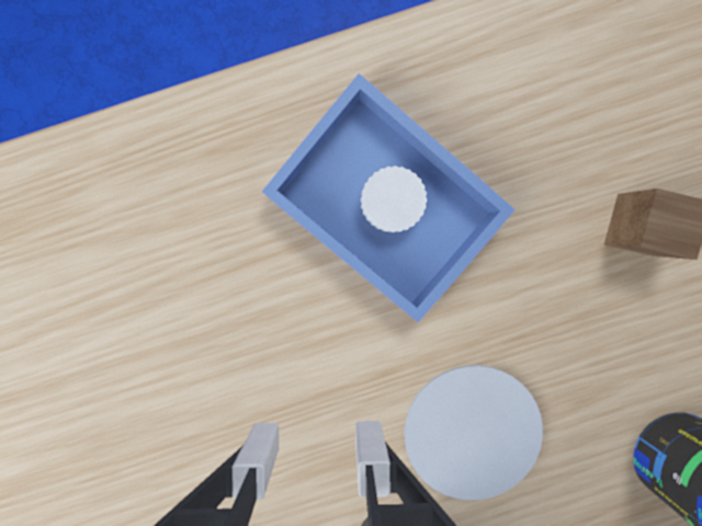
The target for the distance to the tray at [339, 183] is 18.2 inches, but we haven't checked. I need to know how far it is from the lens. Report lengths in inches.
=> 11.5 inches
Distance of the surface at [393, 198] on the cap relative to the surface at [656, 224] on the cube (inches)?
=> 6.6 inches
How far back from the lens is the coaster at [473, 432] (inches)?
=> 12.1 inches
